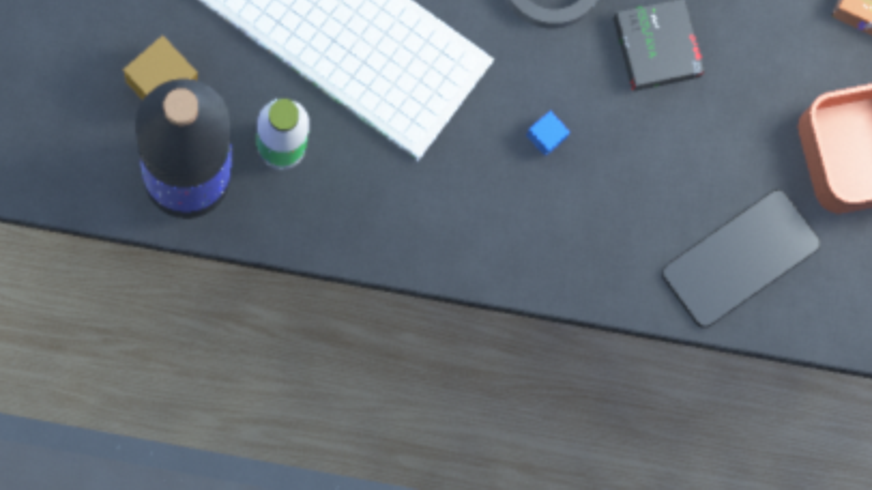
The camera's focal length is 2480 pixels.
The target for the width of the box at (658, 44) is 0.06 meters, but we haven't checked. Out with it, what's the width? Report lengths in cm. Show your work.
Depth ≈ 252.0 cm
Edge pixels: (624, 53), (693, 35)
Apparent size = sqrt((693 - 624)^2 + (53 - 35)^2) = 71 px
Physical size = depth * apparent size / focal length = 252.0 * 71 / 2480 = 7.2 cm
